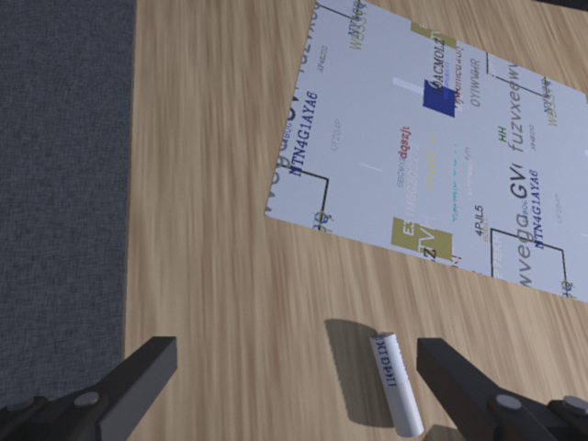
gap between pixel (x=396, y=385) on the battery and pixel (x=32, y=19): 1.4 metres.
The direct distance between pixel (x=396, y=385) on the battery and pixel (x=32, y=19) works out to 1.4 metres.
